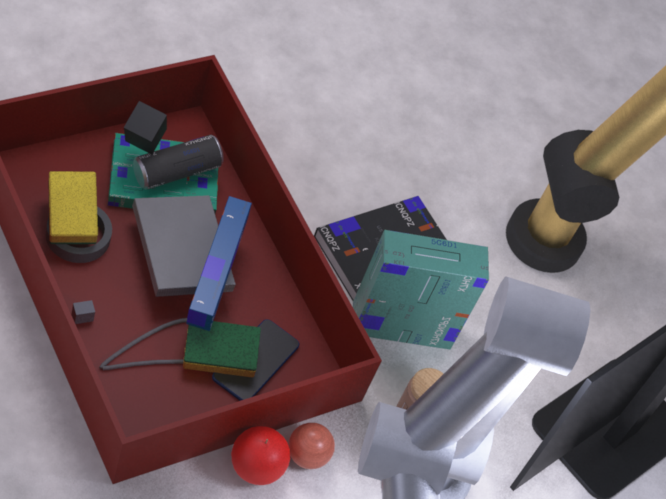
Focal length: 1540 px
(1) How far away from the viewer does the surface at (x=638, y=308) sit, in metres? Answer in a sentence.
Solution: The surface at (x=638, y=308) has a depth from the camera of 2.52 m.
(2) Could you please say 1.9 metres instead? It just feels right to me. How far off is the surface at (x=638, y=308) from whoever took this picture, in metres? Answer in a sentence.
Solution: Relative to the camera, the surface at (x=638, y=308) sits at a depth of 2.52 m.
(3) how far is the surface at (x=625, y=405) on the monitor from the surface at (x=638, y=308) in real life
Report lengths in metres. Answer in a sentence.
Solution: A straight line from the surface at (x=625, y=405) on the monitor to the surface at (x=638, y=308) would be 0.3 m long.
